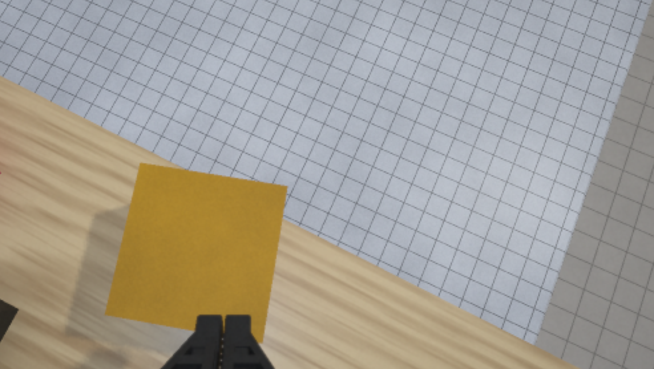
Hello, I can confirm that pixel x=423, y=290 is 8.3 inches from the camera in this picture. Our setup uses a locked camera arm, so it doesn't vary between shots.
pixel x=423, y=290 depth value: 8.3 inches
